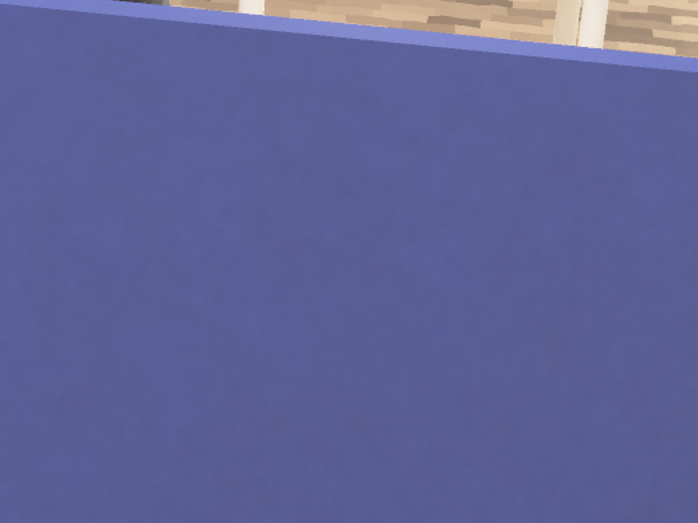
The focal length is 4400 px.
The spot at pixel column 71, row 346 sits 3.1 m from the camera.
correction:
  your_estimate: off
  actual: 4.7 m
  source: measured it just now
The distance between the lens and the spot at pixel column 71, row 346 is 4.7 m.
